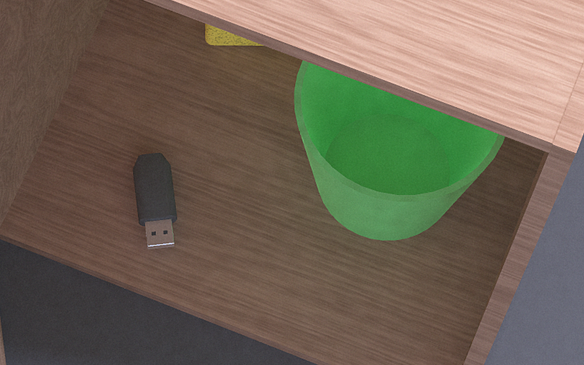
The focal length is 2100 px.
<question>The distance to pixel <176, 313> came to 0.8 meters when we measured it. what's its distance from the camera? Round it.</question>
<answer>0.8 meters.</answer>
